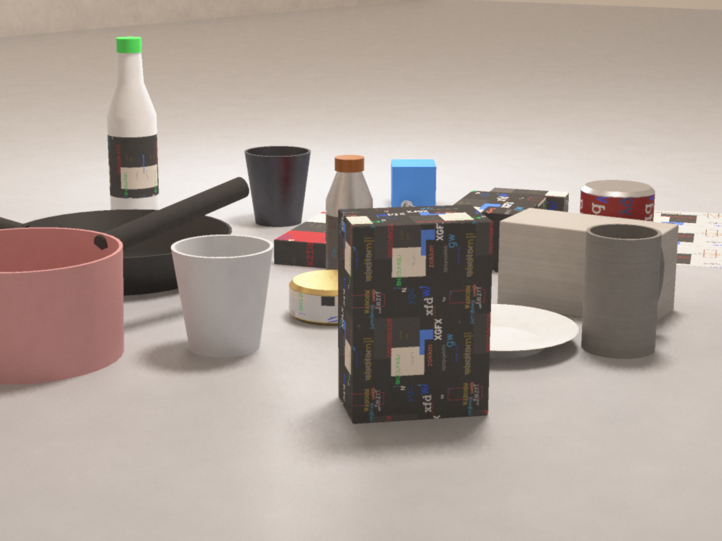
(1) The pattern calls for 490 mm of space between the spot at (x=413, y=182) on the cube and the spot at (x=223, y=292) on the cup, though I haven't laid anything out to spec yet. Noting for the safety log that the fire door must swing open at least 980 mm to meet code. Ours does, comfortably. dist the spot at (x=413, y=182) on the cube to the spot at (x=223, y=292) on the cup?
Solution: 669 mm.
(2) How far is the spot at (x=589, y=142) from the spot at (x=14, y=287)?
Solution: 1446 mm.
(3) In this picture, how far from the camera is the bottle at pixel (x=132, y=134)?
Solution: 1670 mm.
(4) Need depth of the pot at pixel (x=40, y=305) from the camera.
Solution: 1126 mm.
